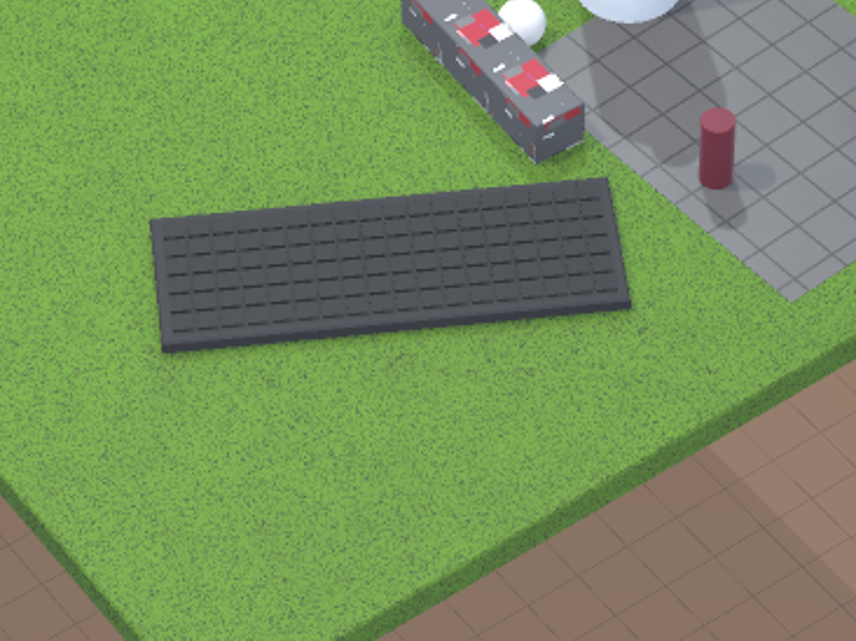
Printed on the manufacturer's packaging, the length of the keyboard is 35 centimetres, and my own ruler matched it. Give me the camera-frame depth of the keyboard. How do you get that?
Real size ≈ 35.0 cm, as given
Edge pixels: (158, 286), (619, 242)
Size in pixels = √((619 - 158)² + (286 - 242)²) = 463 px
Focal length ≈ 4830 px
Depth = focal length · real size / size in pixels = 4830 · 35.0 / 463 = 365.1 cm
